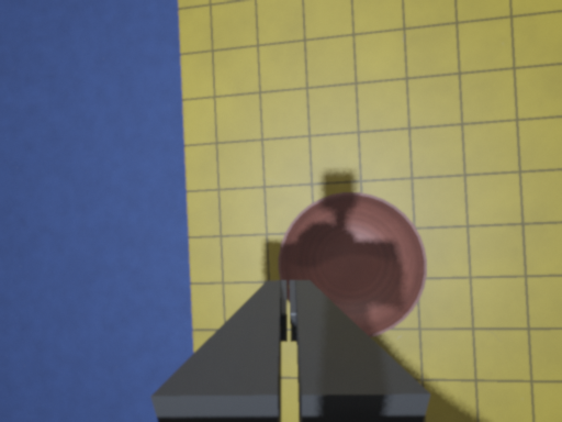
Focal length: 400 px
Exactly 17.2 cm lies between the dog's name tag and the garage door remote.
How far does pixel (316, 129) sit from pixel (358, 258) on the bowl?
16.3 cm
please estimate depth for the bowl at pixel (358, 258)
46.7 cm
